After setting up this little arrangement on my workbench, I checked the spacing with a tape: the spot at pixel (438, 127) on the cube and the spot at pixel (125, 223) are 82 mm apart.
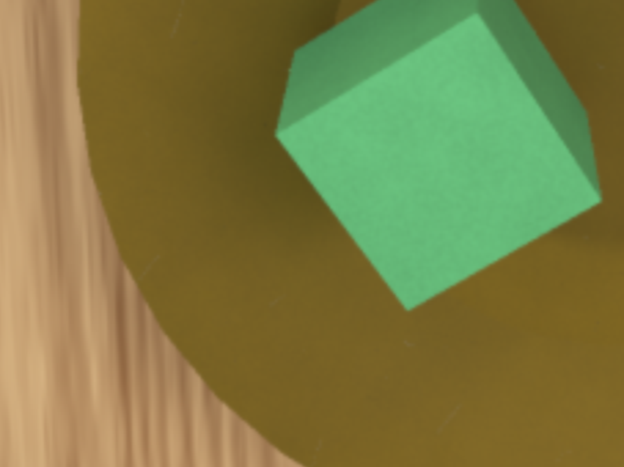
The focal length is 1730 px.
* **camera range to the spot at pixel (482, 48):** 313 mm
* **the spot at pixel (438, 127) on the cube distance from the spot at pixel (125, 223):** 82 mm
